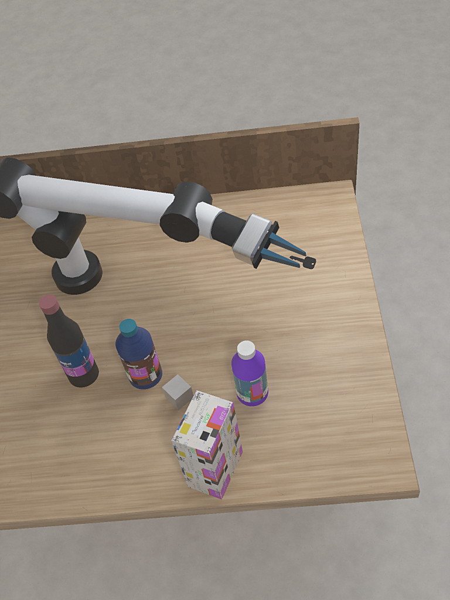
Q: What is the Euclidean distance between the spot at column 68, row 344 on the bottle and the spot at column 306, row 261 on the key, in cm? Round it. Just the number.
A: 44
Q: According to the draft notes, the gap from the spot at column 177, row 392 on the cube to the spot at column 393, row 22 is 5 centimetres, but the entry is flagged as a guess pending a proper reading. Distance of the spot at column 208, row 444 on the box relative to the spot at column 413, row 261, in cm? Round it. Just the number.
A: 143
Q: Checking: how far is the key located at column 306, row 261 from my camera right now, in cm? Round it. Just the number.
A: 126
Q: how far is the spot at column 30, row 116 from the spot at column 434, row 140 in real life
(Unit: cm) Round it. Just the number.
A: 164
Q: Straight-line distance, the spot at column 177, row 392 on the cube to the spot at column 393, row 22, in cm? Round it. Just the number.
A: 245
